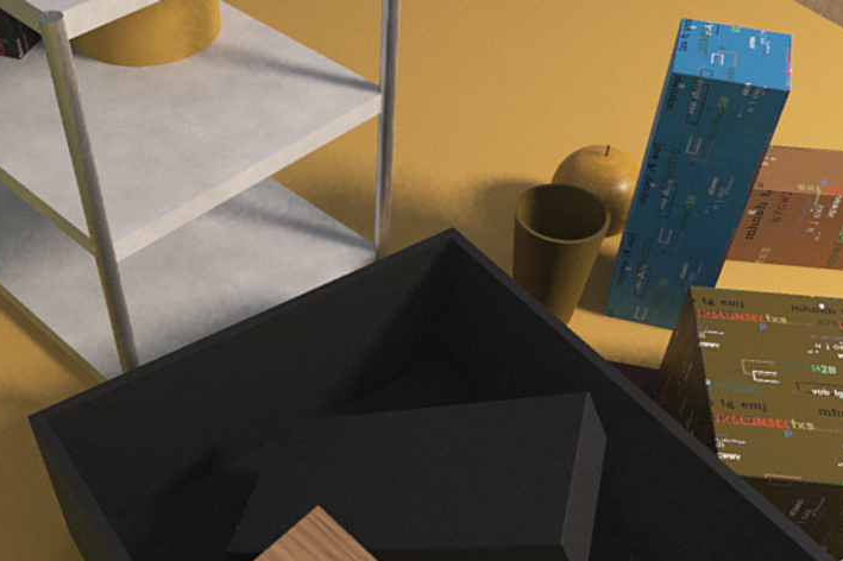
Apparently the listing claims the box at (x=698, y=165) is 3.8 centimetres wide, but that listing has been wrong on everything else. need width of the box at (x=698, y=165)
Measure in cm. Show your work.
Distance from the camera ≈ 66.8 cm
Edges: (642, 160), (752, 190)
Apparent span = √((752 - 642)² + (190 - 160)²) = 114 px
Focal length ≈ 990 px
Physical span = distance from the camera × apparent span / focal length = 66.8 × 114 / 990 = 7.7 cm
